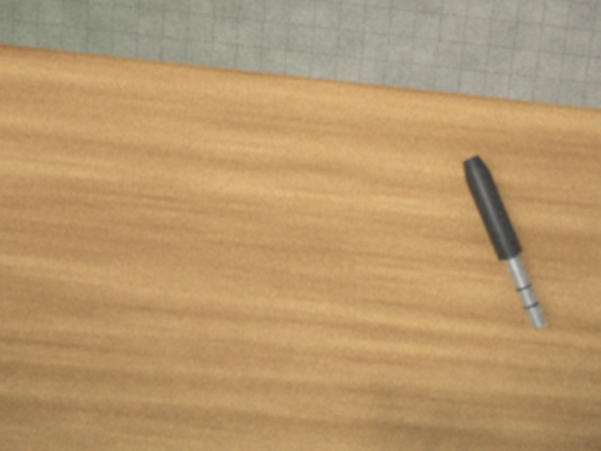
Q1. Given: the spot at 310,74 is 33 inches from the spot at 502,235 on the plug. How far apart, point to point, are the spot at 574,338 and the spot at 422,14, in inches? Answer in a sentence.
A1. I get 33 inches.

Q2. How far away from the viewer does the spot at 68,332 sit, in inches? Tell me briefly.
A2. Depth: 8 inches.

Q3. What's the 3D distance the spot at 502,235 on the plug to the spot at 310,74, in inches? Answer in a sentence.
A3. No need to estimate: it's 33 inches.

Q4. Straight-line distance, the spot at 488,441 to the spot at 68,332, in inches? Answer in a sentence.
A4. I get 6 inches.

